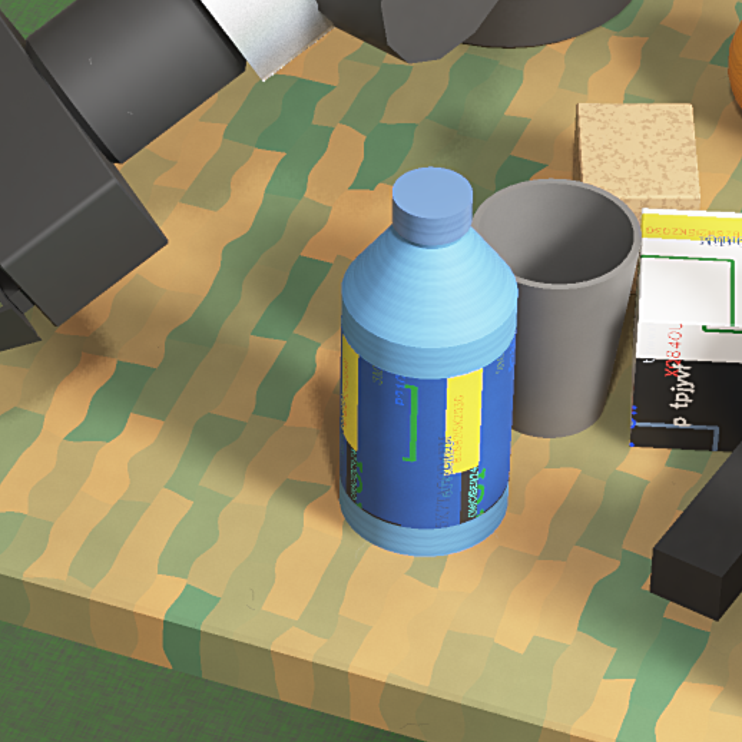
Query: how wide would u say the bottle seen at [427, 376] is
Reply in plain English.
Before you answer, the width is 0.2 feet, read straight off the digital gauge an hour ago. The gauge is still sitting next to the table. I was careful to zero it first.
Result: 0.2 feet
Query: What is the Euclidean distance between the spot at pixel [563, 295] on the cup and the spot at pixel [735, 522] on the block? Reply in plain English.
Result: It comes to 0.3 feet.
